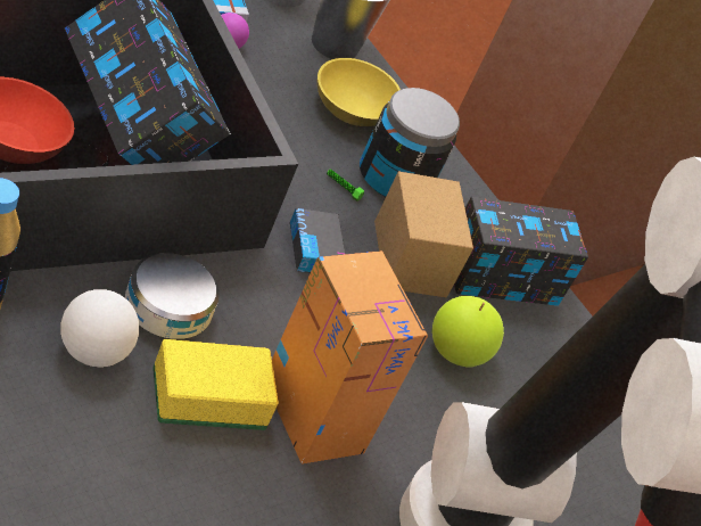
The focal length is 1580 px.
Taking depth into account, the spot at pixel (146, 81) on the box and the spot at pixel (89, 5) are 15 cm apart.
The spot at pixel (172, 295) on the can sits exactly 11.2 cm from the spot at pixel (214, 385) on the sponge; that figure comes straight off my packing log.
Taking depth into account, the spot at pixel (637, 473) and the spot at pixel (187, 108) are 66.6 cm apart.
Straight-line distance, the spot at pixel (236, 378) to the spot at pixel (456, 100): 209.4 cm.
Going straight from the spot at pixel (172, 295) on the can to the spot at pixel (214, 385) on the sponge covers 11.2 cm.
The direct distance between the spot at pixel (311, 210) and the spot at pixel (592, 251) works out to 148.4 cm.
